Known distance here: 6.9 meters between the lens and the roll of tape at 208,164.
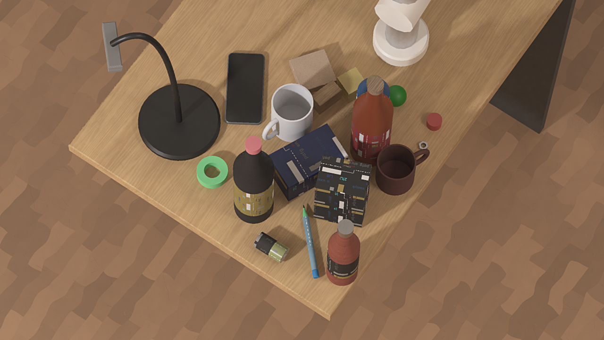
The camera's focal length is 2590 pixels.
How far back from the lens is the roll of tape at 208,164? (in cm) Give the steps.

Depth ≈ 690.0 cm (as stated)
No estimate is needed, so the answer is 690.0 cm.
